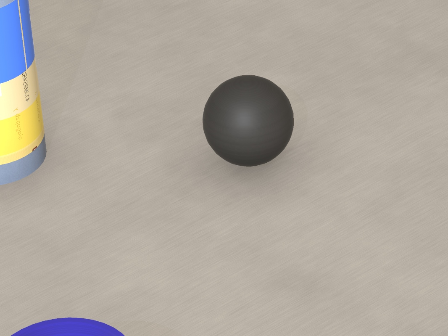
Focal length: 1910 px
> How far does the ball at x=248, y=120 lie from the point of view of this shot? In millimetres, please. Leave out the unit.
1155
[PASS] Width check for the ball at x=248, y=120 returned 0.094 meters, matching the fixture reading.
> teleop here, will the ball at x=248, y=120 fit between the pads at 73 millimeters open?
no
